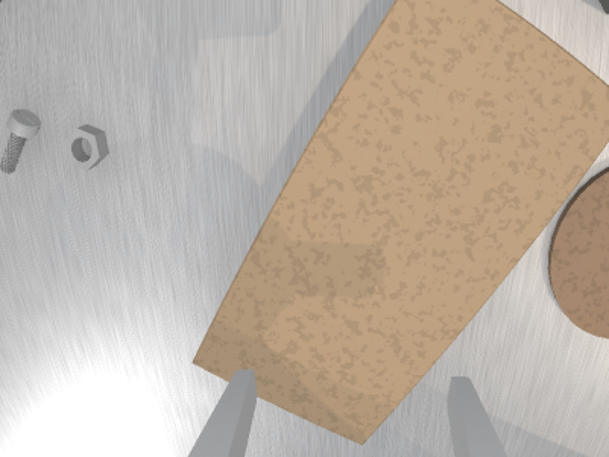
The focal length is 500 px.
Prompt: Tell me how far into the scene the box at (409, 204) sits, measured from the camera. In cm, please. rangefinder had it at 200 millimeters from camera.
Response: Measured from the camera, the box at (409, 204) is 20 centimeters away.

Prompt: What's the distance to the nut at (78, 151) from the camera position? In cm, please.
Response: The nut at (78, 151) has a depth from the camera of 24.9 centimeters.

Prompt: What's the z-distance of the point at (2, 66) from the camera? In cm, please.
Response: Measured from the camera, the point at (2, 66) is 24.2 centimeters away.

